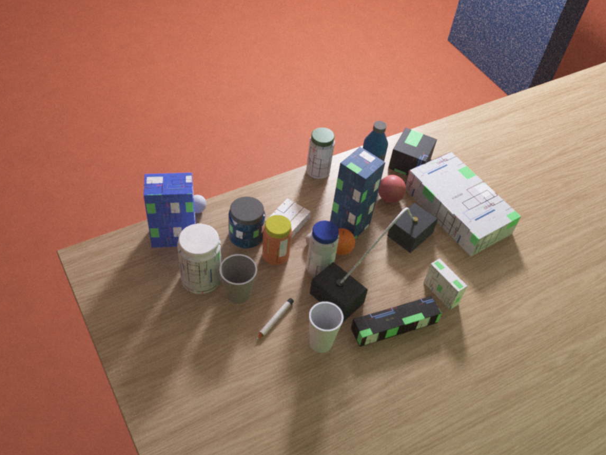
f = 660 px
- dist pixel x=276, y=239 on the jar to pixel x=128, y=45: 1.9 m
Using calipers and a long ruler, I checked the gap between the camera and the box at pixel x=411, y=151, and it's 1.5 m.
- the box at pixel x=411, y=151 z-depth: 1.5 m
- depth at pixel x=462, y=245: 1.4 m
